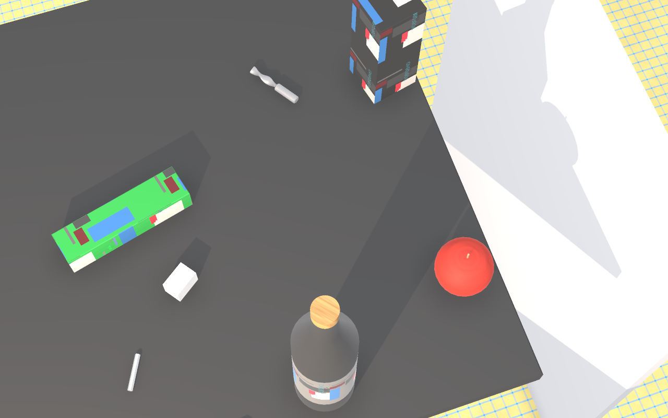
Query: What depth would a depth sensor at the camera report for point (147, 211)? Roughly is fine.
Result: 56 inches.
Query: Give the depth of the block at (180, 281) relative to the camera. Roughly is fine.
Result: 55 inches.
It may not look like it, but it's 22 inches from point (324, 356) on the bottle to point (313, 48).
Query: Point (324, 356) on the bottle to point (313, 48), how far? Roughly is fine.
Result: 22 inches.
